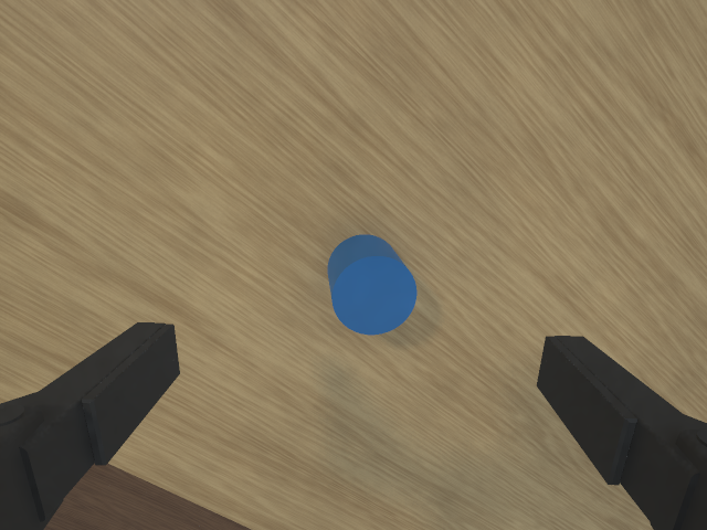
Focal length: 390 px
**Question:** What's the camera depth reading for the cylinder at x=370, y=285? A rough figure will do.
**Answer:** 15 cm

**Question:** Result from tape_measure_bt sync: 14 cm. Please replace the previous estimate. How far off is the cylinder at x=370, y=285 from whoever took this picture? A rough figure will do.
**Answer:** 14 cm

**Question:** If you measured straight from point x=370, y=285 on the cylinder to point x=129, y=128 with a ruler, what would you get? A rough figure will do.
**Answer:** 10 cm

